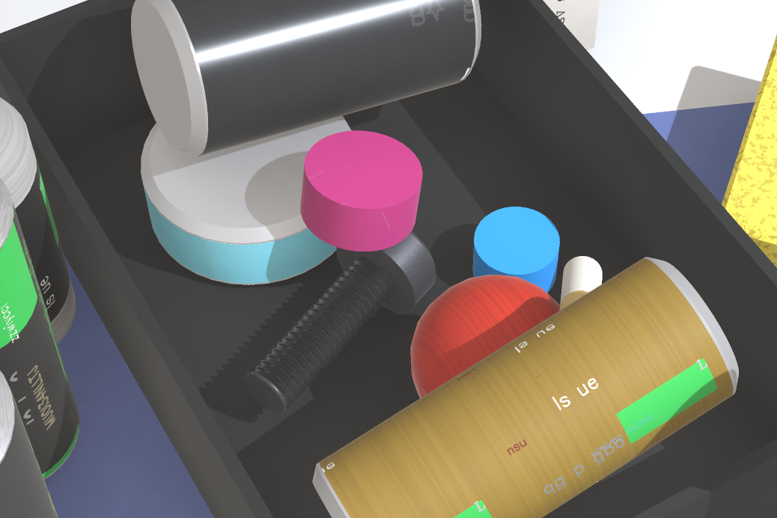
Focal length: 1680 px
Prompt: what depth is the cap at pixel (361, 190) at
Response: 614 mm

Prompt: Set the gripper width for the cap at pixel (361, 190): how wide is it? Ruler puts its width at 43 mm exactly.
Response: 43 mm

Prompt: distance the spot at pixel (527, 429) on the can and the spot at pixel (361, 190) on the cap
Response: 138 mm

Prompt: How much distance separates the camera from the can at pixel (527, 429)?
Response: 513 mm

